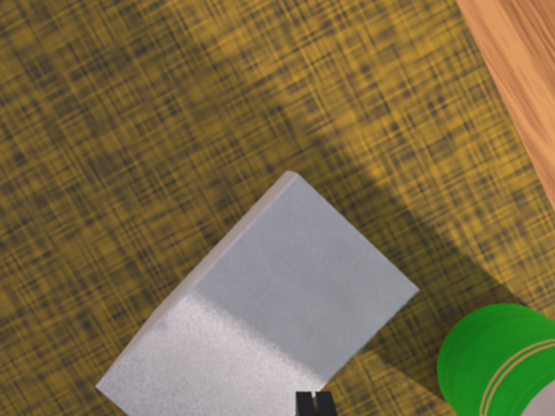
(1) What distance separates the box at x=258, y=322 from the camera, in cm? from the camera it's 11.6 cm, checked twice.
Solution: 11.6 cm.
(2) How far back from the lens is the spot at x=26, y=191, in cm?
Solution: Approx. 17.6 cm.
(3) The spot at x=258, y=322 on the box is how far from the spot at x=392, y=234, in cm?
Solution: Approx. 8.5 cm.
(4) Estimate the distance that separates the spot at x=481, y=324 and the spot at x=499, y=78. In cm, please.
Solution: Approx. 9.7 cm.
